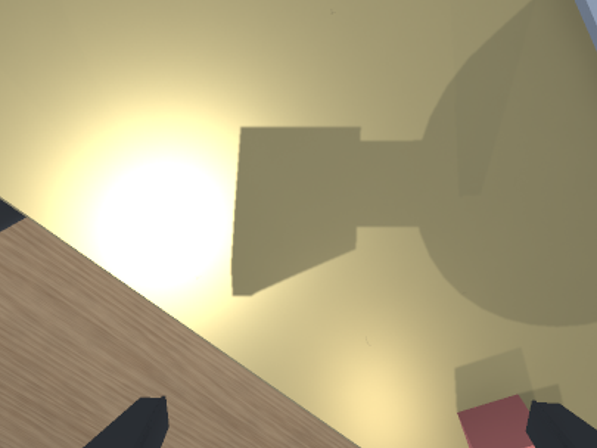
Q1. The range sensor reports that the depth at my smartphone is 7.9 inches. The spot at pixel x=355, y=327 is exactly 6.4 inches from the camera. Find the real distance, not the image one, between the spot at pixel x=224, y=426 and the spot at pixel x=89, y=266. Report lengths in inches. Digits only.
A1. 18.3

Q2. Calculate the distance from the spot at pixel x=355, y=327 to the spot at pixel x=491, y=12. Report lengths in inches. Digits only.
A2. 4.1

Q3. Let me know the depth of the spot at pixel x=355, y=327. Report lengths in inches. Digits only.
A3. 6.4

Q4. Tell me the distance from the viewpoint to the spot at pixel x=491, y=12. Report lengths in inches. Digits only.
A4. 5.2

